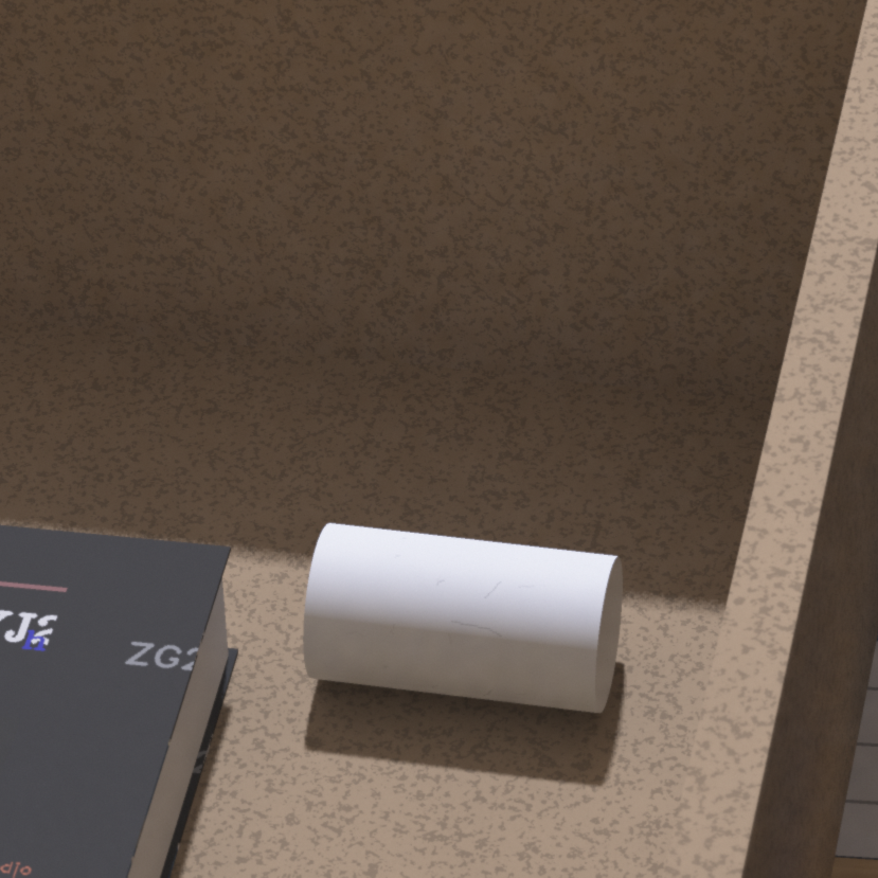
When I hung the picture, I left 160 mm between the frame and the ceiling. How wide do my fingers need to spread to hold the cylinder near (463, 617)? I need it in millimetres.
29 mm
